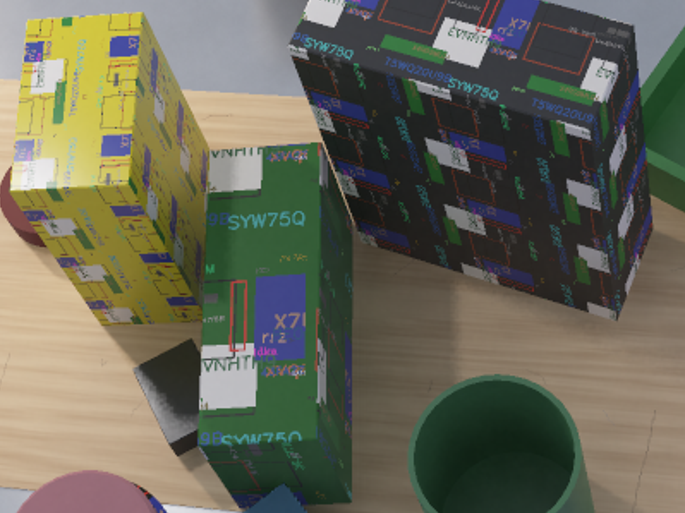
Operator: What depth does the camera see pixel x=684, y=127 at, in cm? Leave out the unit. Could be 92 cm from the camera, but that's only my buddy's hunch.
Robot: 117
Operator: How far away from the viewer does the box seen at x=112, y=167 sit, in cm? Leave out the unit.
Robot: 103
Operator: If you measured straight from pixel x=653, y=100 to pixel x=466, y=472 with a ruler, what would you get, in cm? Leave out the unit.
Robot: 23
